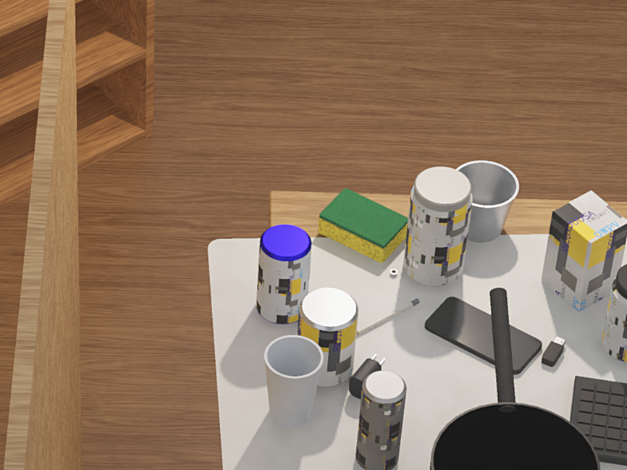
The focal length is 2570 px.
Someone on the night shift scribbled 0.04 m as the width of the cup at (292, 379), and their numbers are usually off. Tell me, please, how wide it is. 0.06 m
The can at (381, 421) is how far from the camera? 3.06 m
